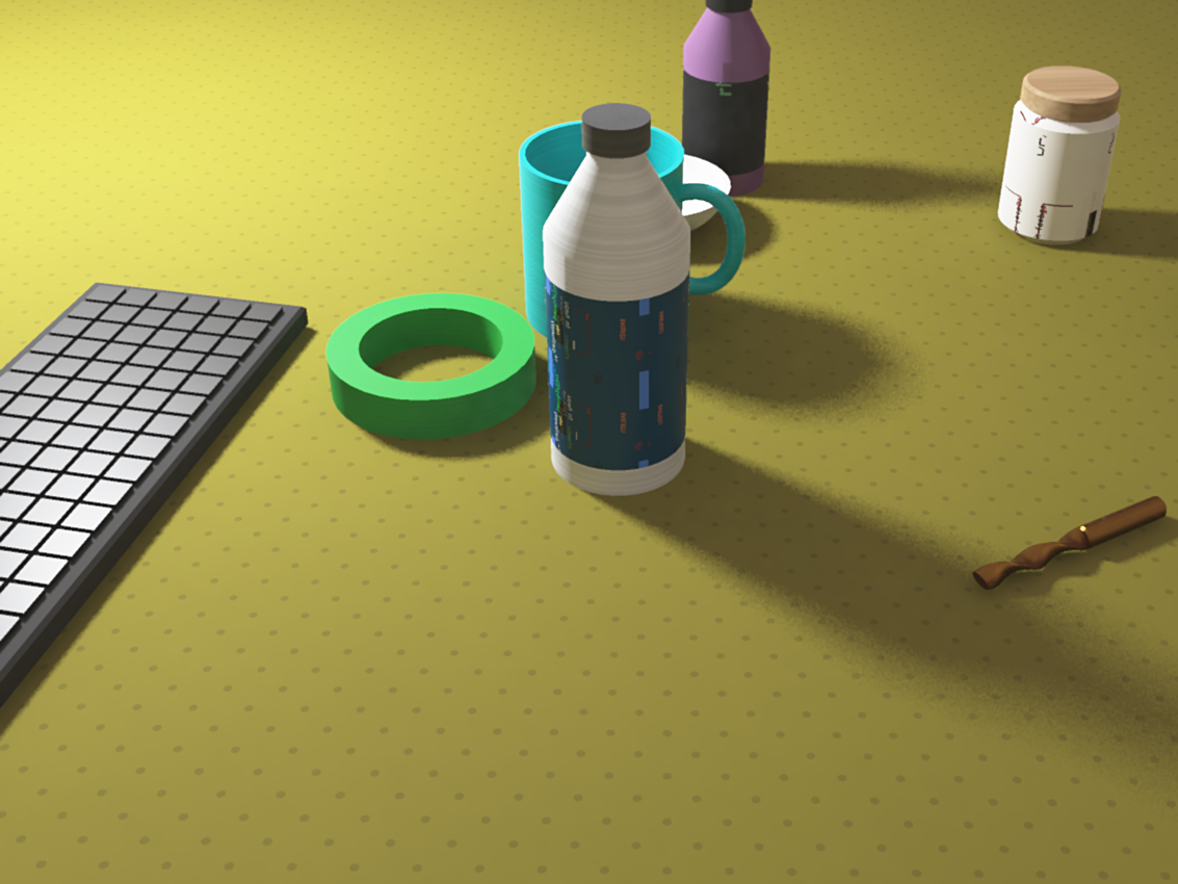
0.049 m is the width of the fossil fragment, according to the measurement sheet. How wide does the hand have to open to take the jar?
0.062 m

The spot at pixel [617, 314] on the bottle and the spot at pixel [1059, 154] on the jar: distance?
0.373 m

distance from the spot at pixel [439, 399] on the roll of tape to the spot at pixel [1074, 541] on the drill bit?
0.314 m

